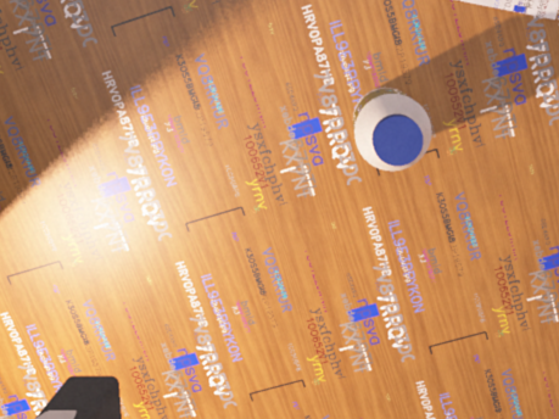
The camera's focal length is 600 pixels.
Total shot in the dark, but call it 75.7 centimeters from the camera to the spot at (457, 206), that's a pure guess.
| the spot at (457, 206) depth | 47.8 centimeters |
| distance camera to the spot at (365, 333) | 51.3 centimeters |
